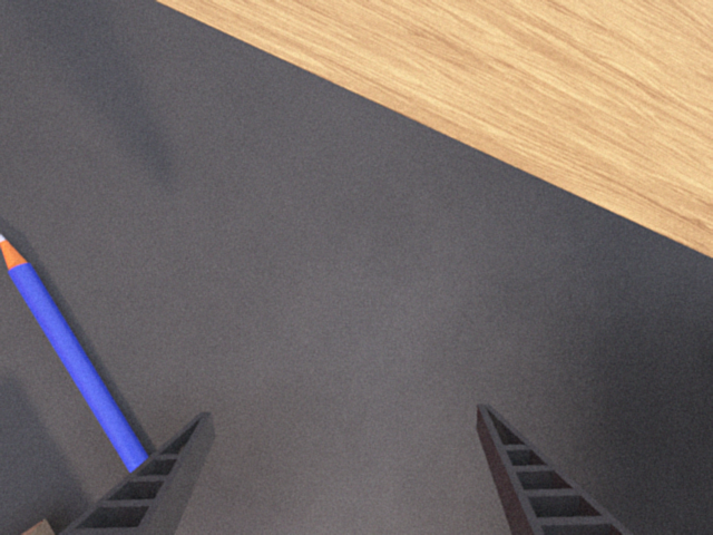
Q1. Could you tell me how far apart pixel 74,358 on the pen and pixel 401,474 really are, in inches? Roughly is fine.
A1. 6

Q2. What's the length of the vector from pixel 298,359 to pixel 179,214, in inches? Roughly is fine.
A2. 4

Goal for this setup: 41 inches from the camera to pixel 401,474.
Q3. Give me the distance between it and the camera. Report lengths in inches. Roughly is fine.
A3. 9

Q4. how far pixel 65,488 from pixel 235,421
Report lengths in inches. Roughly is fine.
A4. 3

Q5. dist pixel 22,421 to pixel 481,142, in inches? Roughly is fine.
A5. 44

